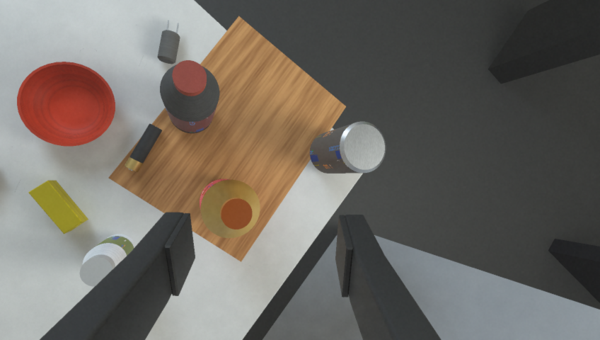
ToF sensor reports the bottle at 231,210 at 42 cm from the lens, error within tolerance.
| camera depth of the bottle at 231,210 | 42 cm |
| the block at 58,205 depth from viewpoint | 53 cm |
